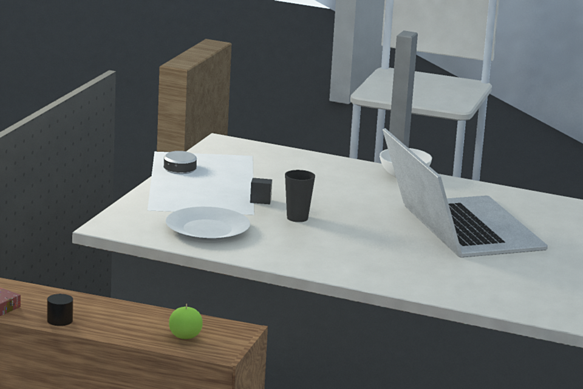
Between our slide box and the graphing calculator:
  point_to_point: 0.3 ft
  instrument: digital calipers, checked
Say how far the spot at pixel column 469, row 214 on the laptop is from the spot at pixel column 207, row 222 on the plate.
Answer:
roughly 2.1 ft
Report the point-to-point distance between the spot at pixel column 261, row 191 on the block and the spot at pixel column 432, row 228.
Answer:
roughly 1.4 ft
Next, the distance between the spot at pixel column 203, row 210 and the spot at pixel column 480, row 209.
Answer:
roughly 2.3 ft
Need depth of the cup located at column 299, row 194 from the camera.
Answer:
roughly 14.6 ft
